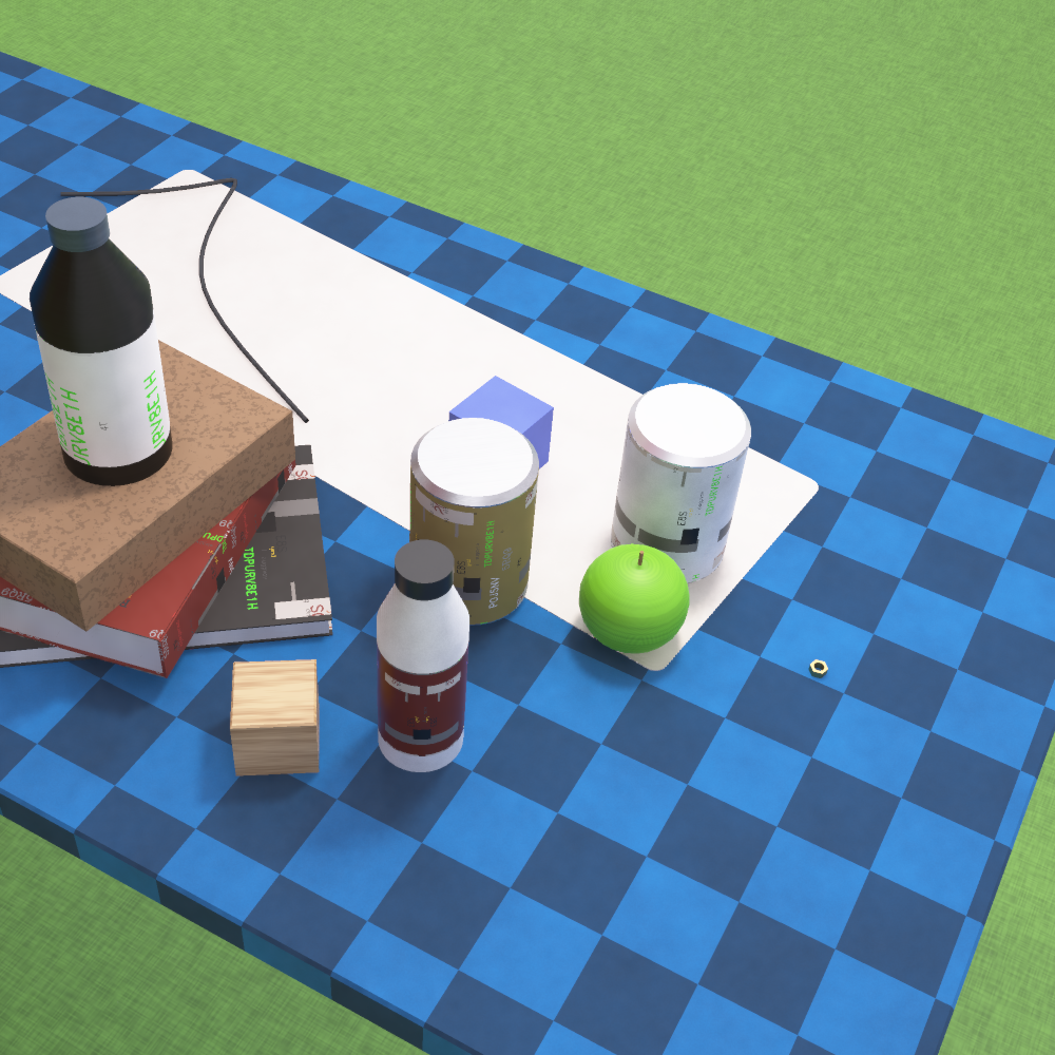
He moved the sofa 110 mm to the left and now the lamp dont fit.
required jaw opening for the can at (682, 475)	72 mm
